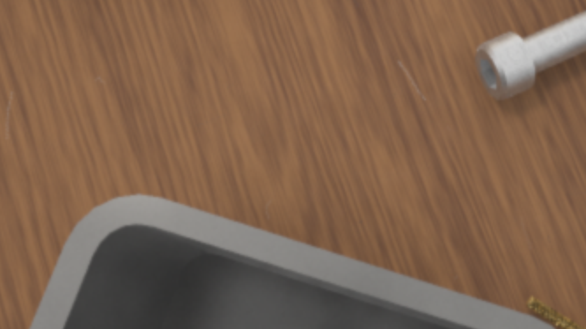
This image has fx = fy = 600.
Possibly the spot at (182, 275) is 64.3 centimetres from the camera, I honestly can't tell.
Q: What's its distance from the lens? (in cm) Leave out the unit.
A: 24.4
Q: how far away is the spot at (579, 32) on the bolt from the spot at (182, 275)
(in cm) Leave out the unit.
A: 18.8
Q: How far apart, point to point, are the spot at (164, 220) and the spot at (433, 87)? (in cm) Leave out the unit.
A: 14.2
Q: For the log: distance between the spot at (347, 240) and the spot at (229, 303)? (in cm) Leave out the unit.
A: 5.3
